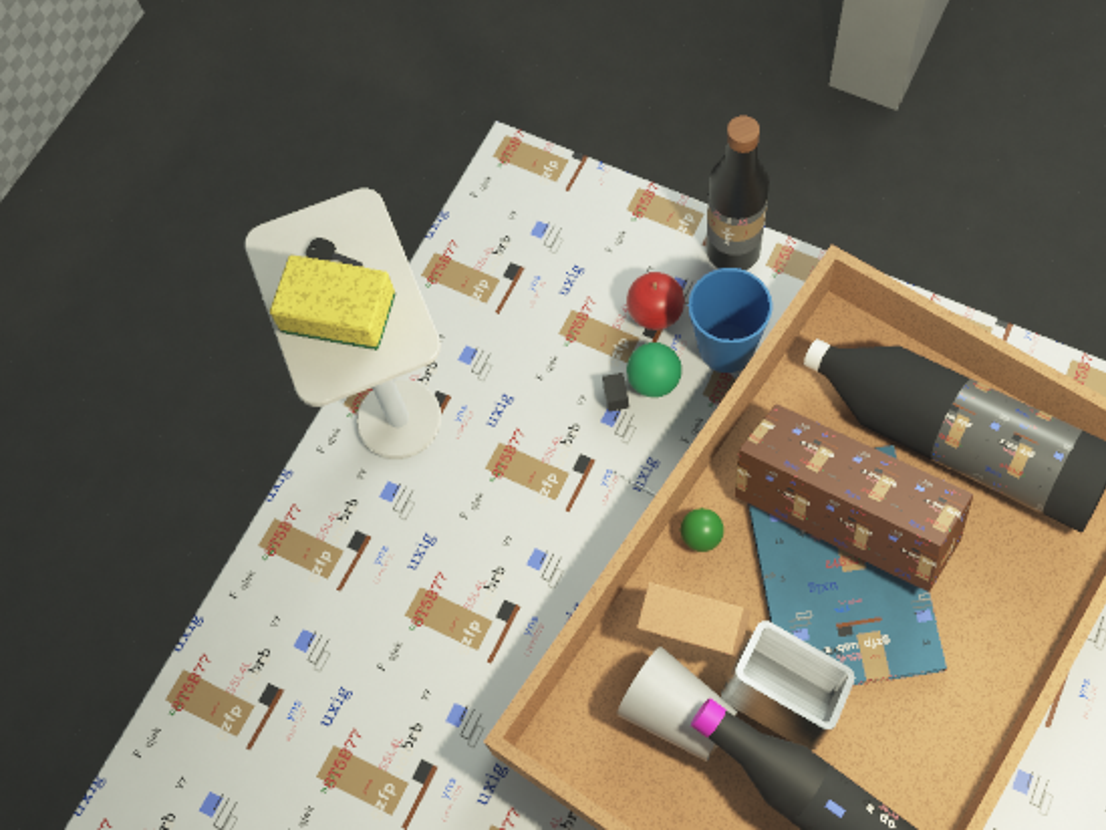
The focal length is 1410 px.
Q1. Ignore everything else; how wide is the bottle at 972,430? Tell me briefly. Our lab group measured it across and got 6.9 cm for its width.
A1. 6.9 cm wide.

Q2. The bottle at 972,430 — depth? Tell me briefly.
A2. 105.6 cm from the camera.

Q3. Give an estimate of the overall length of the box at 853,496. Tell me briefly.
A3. 17 cm.

